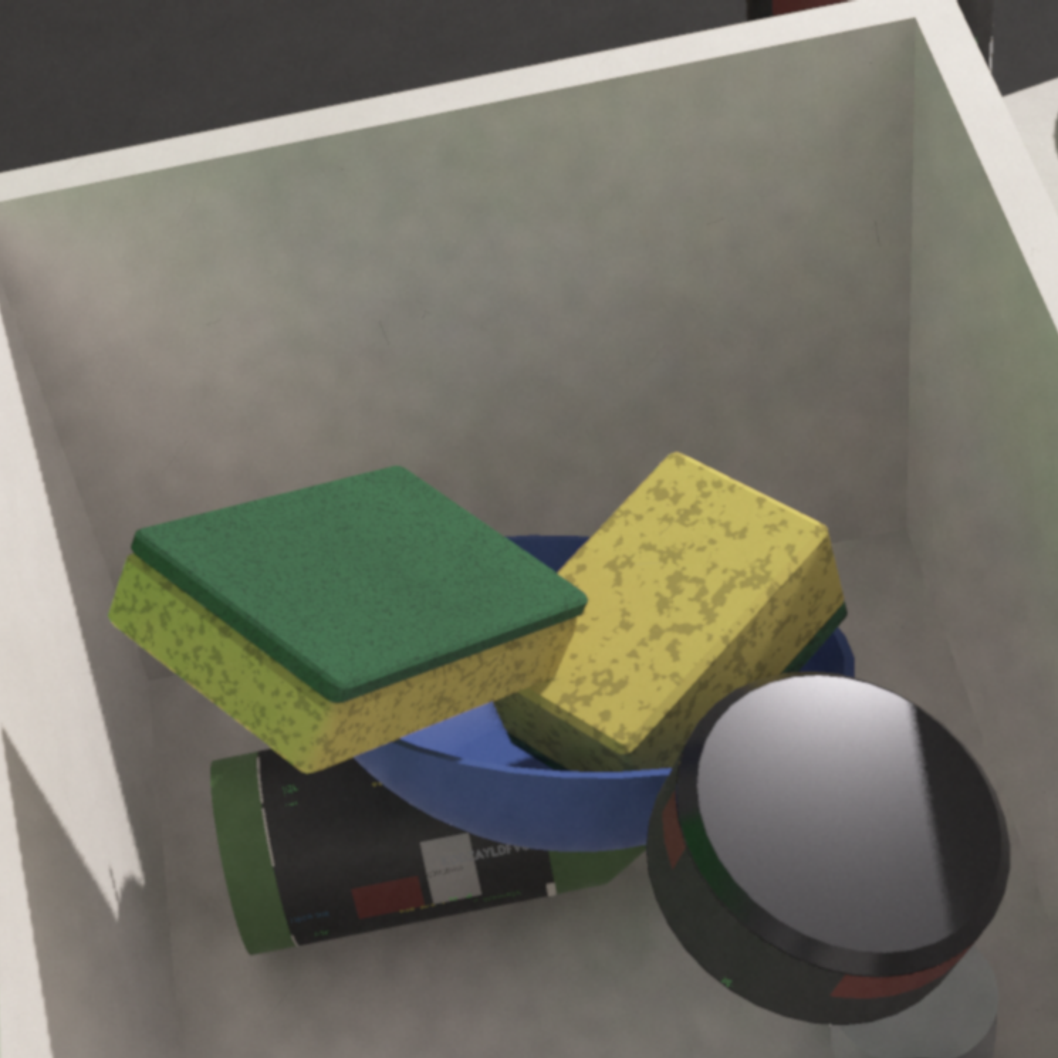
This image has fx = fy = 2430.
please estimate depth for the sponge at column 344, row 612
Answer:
~22.8 in.
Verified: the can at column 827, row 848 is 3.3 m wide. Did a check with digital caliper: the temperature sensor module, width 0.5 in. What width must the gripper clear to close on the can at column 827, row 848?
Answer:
About 3.3 in, going by the photo. Is 3.3 m a typo?
